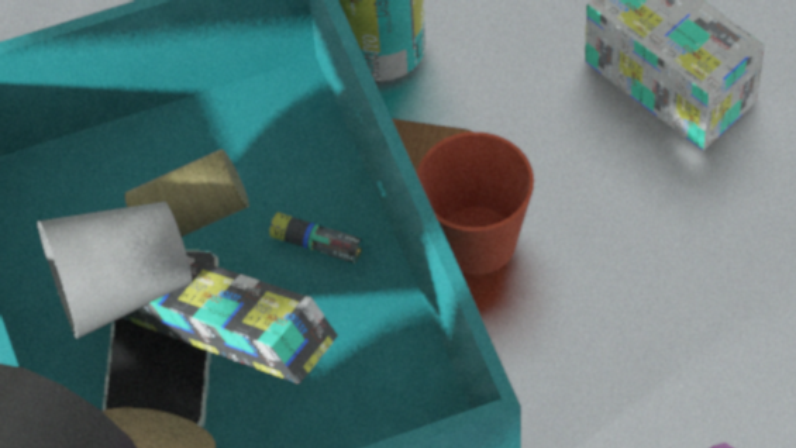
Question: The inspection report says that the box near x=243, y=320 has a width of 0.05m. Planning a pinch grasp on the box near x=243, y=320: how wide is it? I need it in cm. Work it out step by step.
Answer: Physical size = 5.0 cm, as given
So the width is 5.0 cm.
